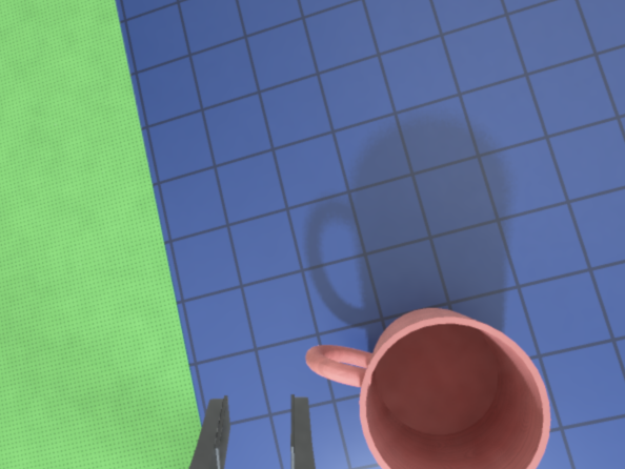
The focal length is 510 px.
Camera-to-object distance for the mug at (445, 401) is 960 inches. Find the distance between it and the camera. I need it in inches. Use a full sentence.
About 13.5 inches, going by the photo. Is 960 inches a typo?
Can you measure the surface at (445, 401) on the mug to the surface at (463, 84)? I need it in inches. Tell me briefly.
approx 8.7 inches
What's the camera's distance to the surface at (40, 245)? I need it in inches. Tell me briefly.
I'd estimate 53.4 inches.
